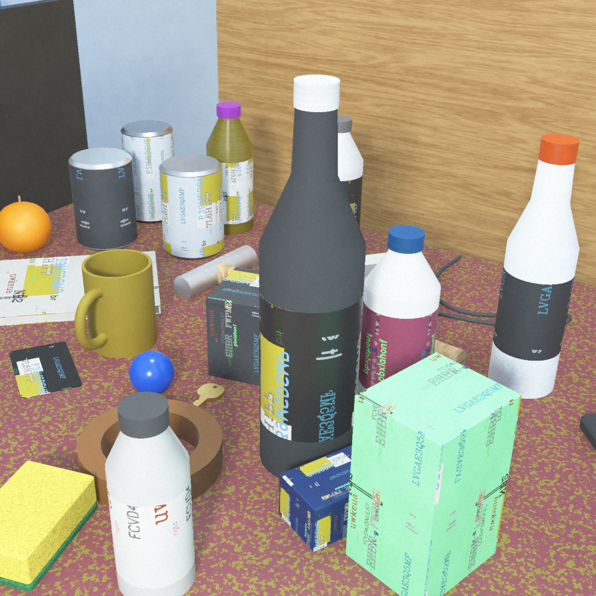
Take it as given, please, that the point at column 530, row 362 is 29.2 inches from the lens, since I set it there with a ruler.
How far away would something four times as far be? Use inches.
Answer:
That comes to 116.8 inches.
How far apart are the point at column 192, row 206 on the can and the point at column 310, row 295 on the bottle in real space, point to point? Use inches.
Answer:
I get 17 inches.
